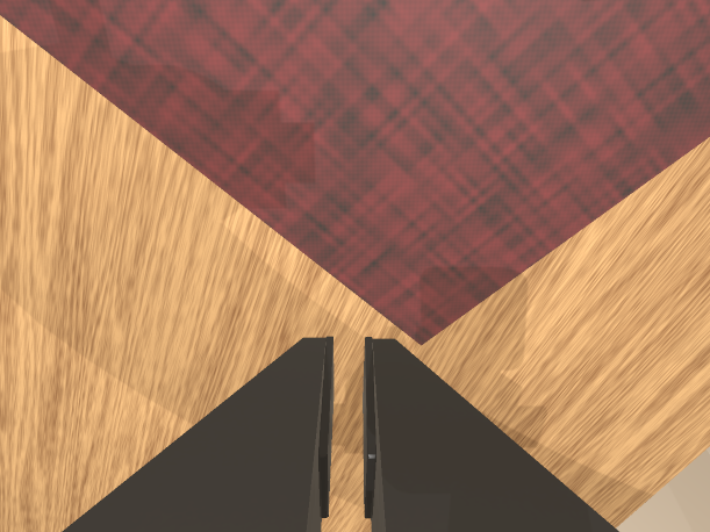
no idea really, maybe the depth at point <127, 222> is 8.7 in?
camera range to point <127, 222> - 9.6 in
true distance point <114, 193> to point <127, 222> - 0.6 in
